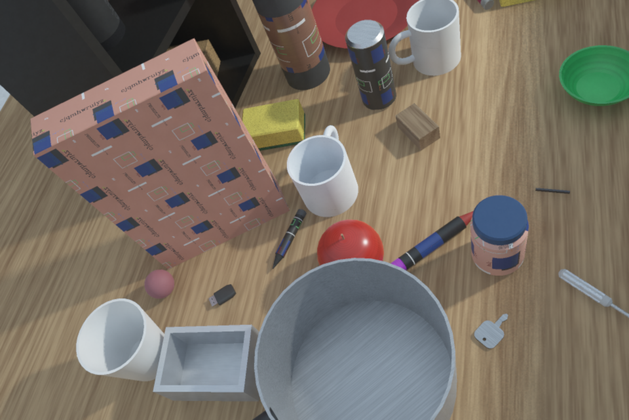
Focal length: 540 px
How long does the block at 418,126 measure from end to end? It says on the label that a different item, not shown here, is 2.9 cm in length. 6.3 cm end to end.
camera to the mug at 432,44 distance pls It's about 77.9 cm away.
